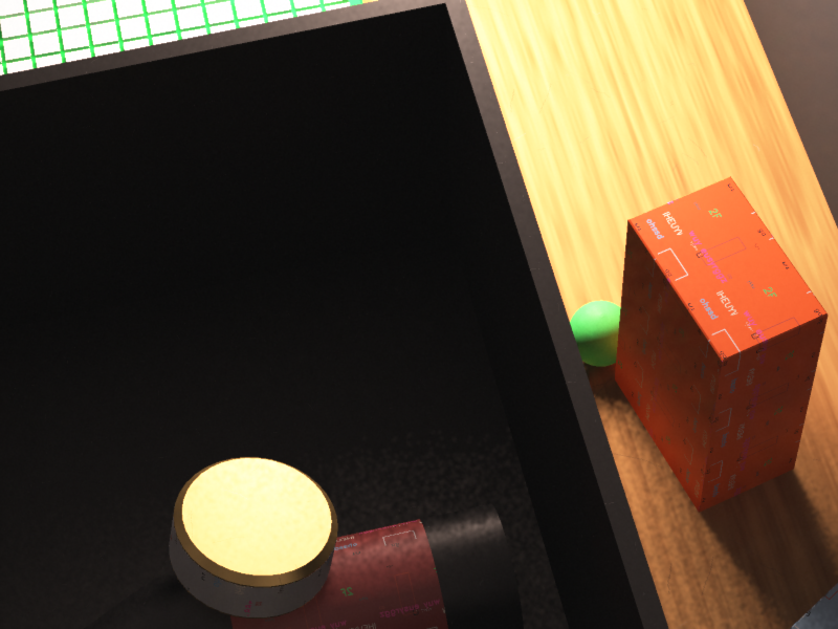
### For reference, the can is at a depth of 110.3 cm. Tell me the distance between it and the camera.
110.3 cm

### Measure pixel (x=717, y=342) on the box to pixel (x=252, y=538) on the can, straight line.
24.3 cm

